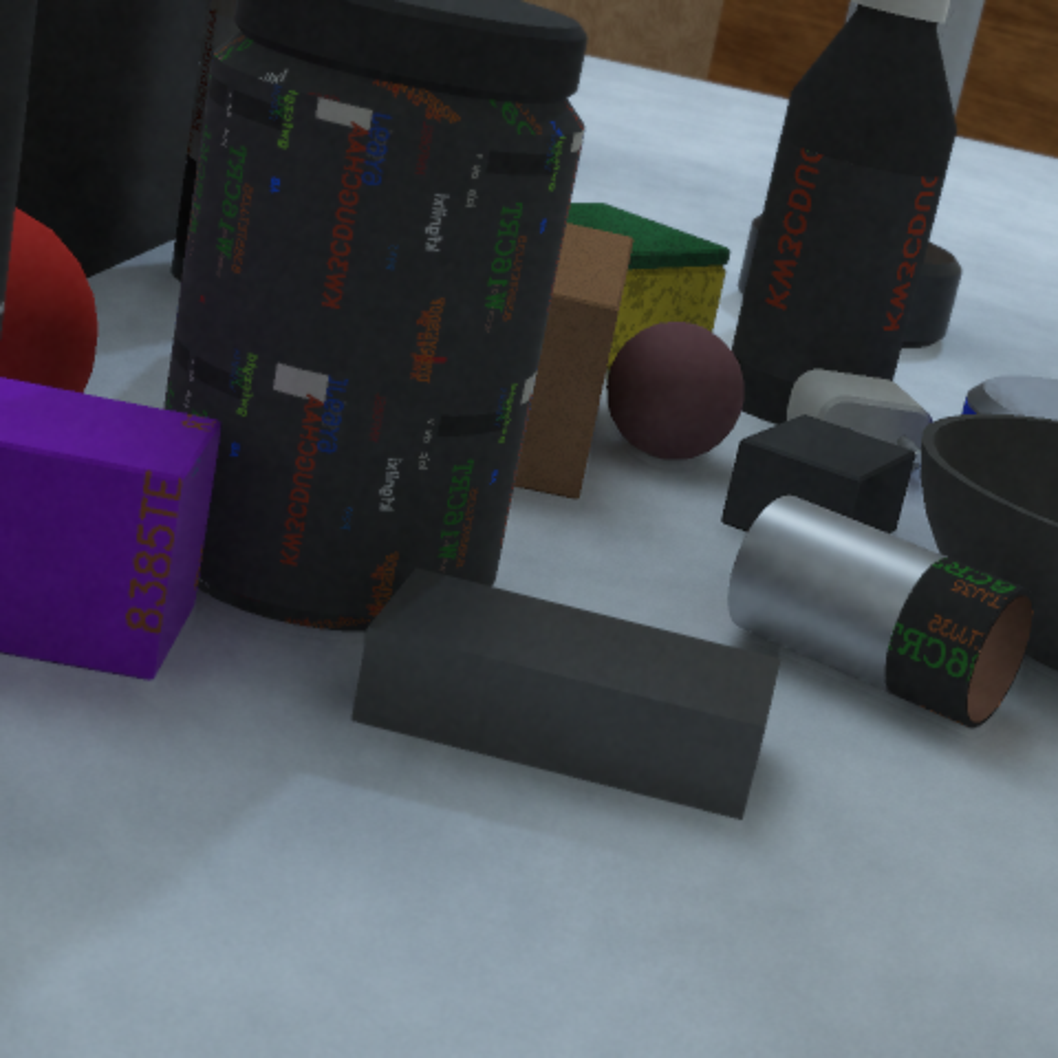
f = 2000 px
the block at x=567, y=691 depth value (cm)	37
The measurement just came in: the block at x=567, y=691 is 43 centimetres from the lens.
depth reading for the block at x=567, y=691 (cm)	43
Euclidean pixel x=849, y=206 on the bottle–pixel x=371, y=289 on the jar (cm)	31
